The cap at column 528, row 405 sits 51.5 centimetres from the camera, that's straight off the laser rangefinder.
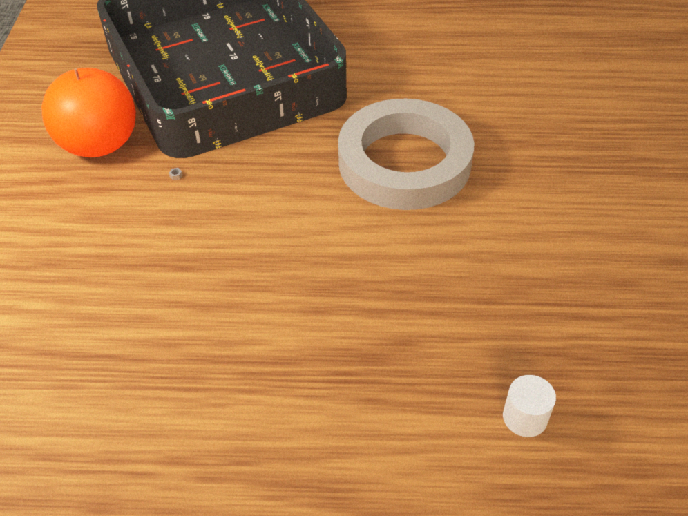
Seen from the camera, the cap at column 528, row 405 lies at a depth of 51.5 centimetres.
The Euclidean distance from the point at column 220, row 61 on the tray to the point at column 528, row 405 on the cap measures 47.1 centimetres.
